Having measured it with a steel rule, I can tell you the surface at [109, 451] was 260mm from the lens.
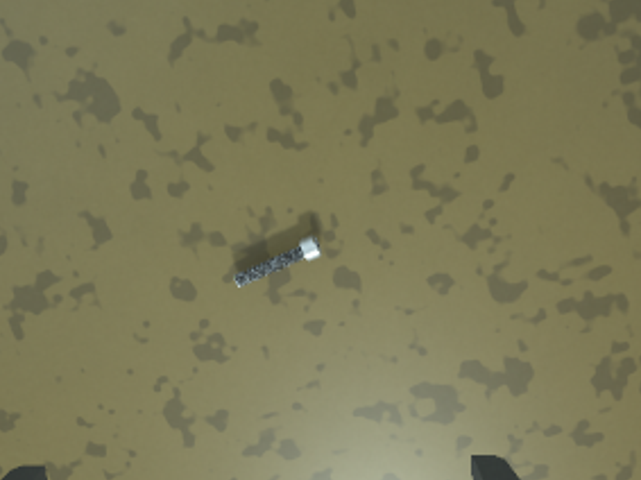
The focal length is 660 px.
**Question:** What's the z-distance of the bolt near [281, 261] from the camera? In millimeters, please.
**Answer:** 228

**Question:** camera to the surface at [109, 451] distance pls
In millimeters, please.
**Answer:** 260

